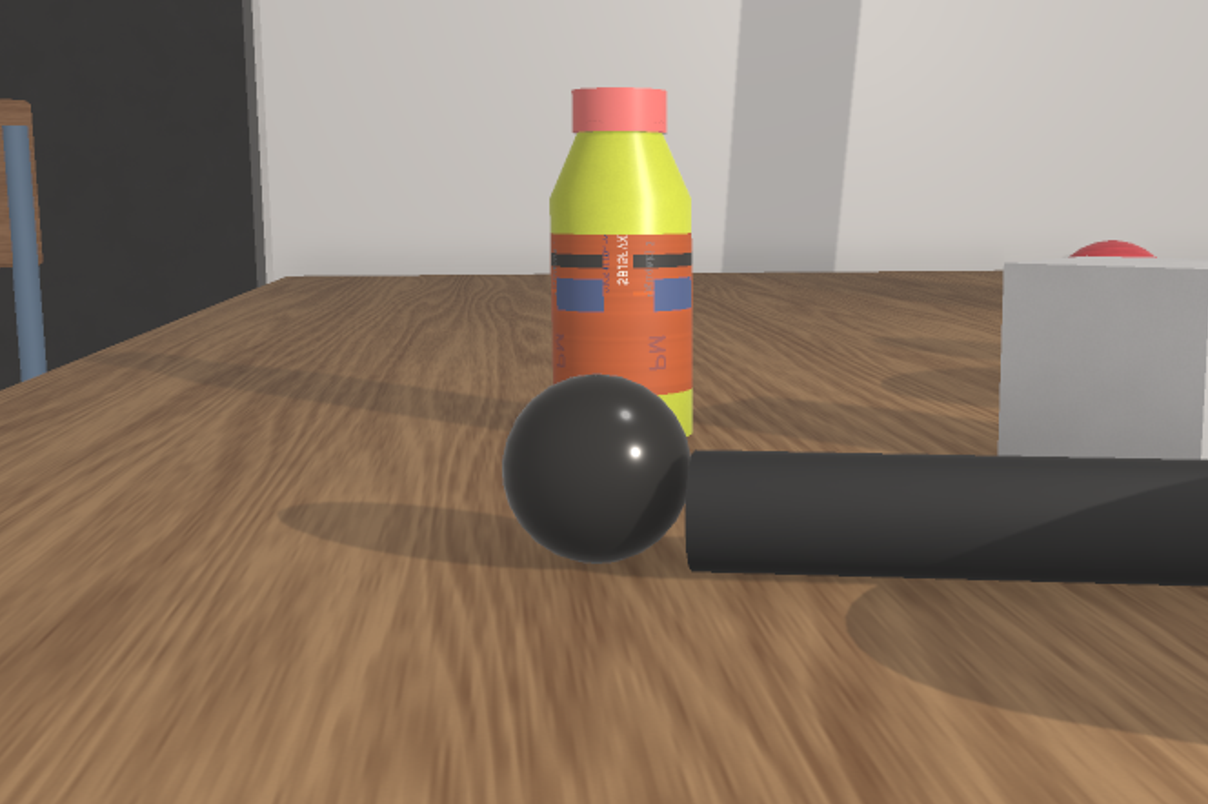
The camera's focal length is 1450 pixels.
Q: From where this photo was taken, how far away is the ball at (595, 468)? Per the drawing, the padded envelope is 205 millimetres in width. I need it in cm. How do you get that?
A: Real size ≈ 3.7 cm
Edge pixels: (503, 469), (686, 469)
Size in the image = 686 − 503 = 183 px
Distance = focal length × real size / size in the image = 1450 × 3.7 / 183 = 29.3 cm
